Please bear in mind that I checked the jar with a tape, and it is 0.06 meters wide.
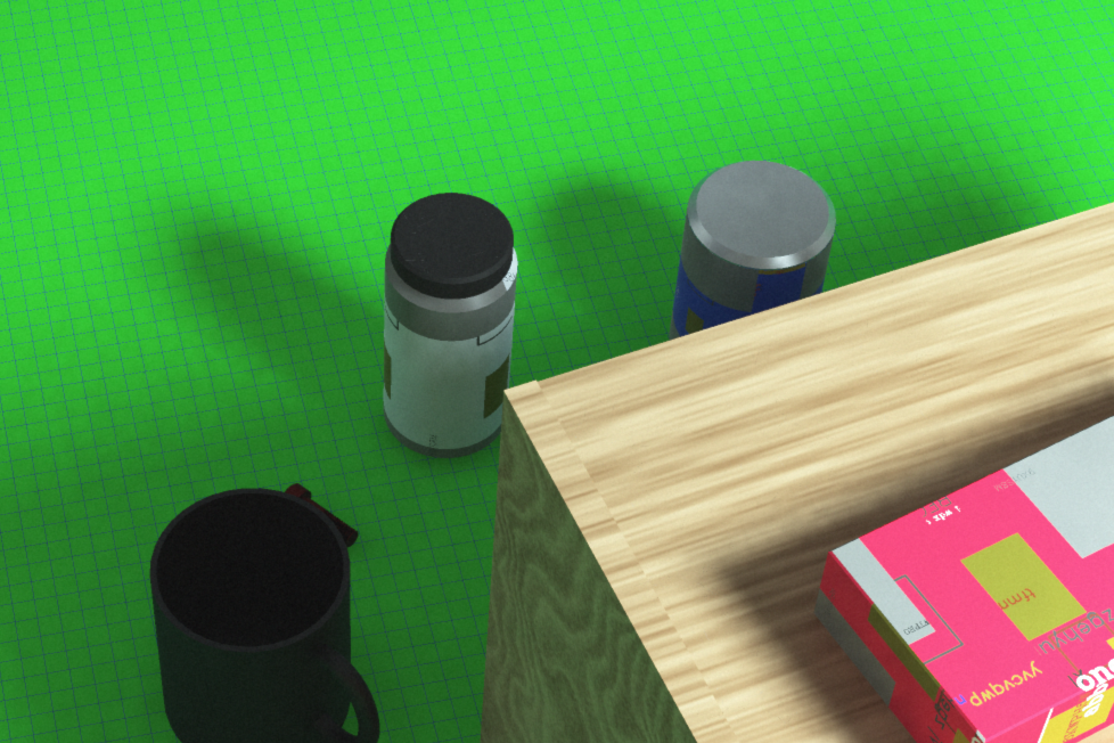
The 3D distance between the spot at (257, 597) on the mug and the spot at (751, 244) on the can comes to 0.28 meters.
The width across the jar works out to 0.06 meters.
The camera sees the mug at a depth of 1.22 meters.
